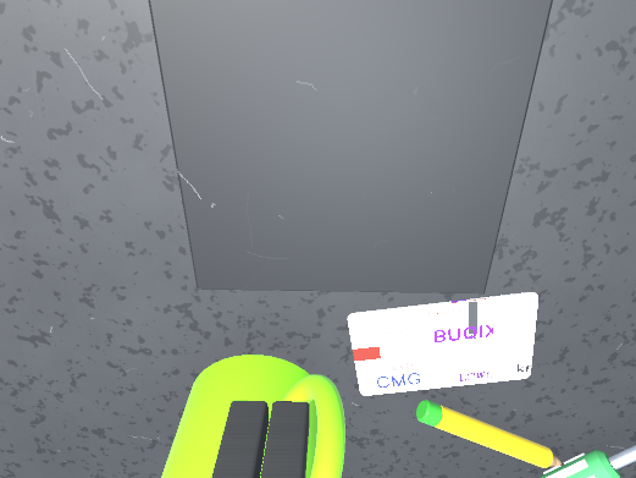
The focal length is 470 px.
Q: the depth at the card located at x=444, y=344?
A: Depth: 21.7 cm.
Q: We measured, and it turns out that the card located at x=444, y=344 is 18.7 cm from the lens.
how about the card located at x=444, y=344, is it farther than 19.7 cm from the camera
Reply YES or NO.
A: NO
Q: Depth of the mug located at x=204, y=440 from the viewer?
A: The camera is 16 cm from the mug located at x=204, y=440.
